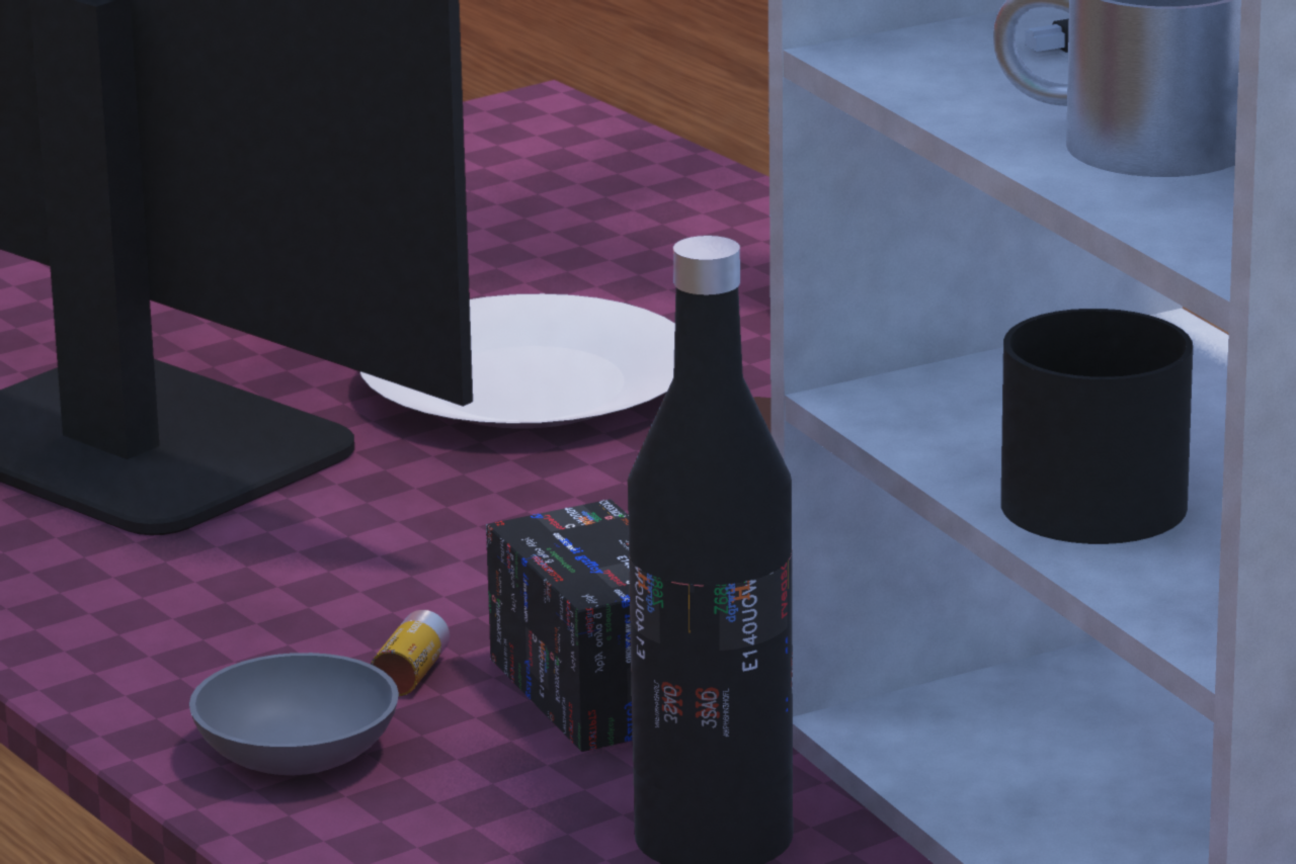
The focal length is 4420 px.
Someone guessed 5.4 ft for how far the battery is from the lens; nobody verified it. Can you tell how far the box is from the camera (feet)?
7.2
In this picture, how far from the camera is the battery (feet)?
7.4
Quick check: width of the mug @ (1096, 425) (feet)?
0.3
